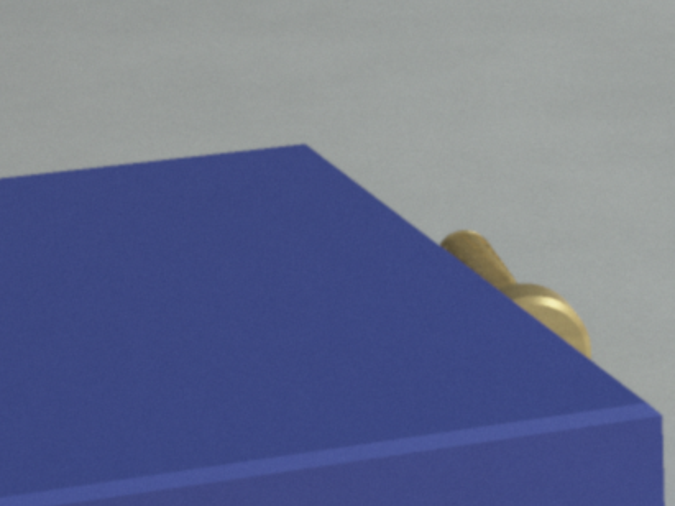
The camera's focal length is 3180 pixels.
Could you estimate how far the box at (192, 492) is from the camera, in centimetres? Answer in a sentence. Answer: The depth is 20.9 cm.
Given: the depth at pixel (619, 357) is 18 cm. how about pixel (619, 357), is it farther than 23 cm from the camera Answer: No.
